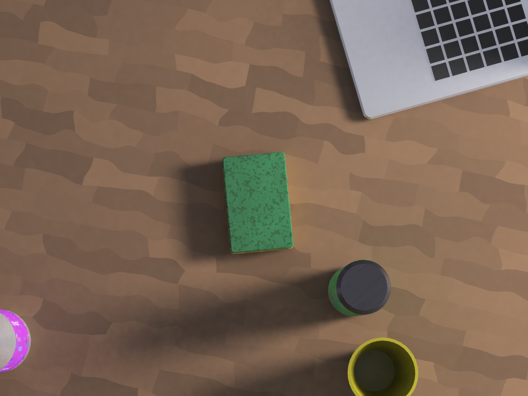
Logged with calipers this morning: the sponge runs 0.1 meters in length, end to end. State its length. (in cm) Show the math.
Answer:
Physical span = 10.0 cm (as stated)
So the length is 10.0 cm.
